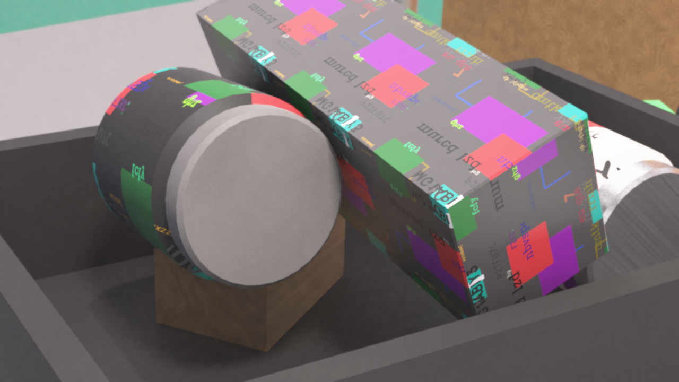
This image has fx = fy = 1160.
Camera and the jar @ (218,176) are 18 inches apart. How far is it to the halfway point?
That comes to 9 inches.
